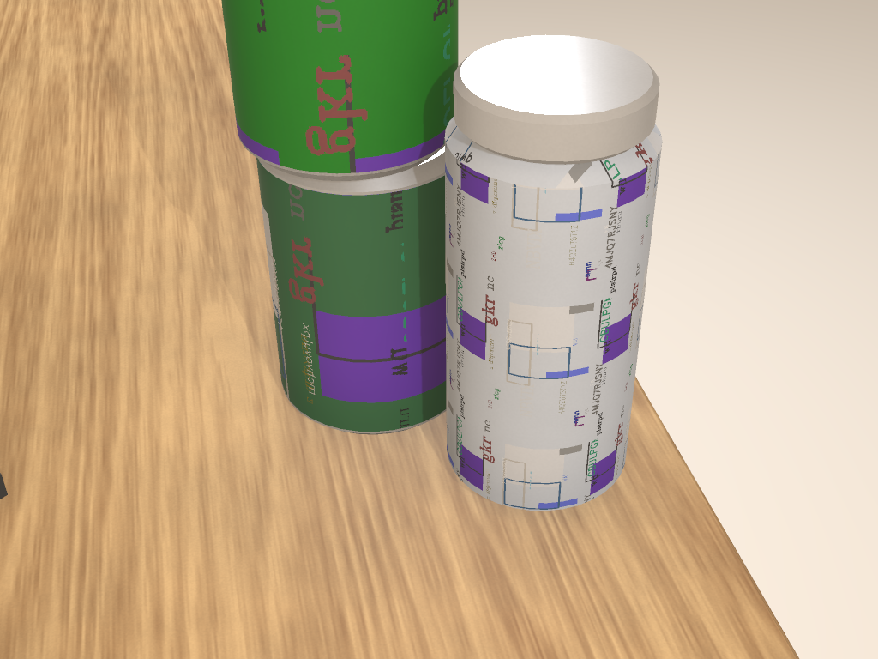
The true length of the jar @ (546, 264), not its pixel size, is 15.6 centimetres.
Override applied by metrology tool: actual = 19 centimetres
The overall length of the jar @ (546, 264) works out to 19 centimetres.
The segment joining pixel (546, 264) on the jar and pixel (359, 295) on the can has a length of 10 centimetres.
